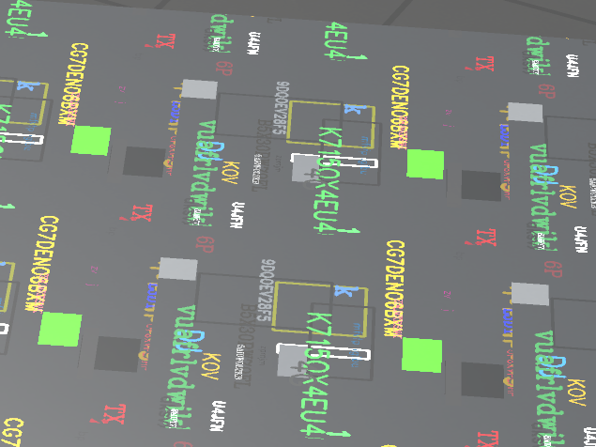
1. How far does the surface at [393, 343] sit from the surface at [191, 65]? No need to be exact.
That's roughly 9 centimetres.
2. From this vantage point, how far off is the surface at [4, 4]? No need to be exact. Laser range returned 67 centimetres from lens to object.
The camera is 67 centimetres from the surface at [4, 4].
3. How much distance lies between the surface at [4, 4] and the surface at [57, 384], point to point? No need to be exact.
12 centimetres
